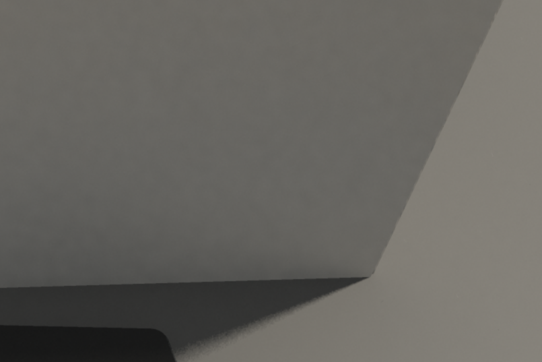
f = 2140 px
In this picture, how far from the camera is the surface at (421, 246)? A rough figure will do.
I'd estimate 5 ft.
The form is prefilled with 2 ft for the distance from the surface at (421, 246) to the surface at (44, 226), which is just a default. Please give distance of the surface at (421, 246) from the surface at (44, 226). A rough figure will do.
Around 1 ft.
